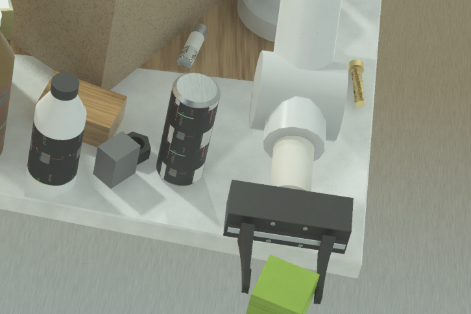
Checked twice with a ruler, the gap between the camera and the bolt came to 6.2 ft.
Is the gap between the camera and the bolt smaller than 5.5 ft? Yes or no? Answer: No.
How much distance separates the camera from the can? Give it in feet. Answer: 5.7 ft.
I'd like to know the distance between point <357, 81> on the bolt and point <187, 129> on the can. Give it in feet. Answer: 0.8 ft.
